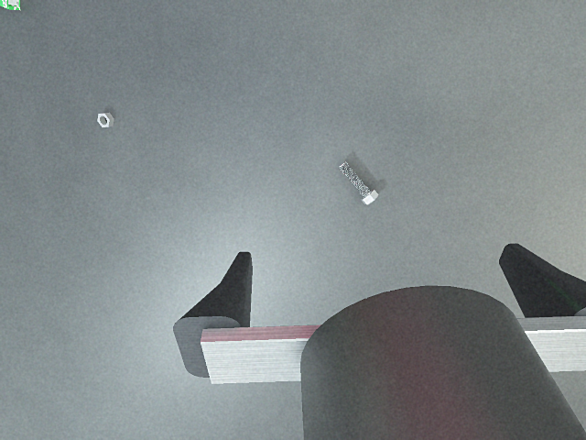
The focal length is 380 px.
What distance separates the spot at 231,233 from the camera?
Approximately 11.4 inches.
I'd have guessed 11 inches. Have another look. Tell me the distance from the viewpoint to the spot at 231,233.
Approximately 11.4 inches.
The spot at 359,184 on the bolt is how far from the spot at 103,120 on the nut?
Approximately 7.6 inches.
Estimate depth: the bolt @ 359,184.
Approximately 9.3 inches.
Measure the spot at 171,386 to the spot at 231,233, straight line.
Approximately 7.9 inches.
